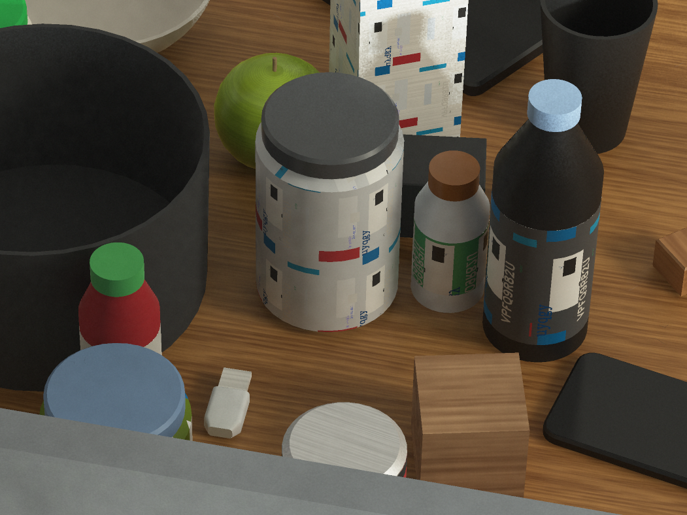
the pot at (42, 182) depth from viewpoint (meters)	1.91
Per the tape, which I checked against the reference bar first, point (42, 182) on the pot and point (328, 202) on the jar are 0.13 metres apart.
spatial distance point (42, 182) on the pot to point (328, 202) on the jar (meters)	0.13
